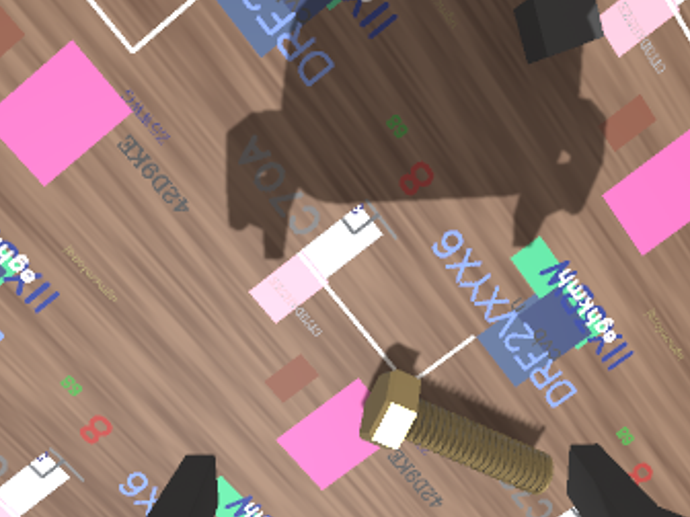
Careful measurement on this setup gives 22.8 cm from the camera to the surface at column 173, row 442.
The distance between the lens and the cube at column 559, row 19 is 18.5 cm.
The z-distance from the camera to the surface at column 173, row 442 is 22.8 cm.
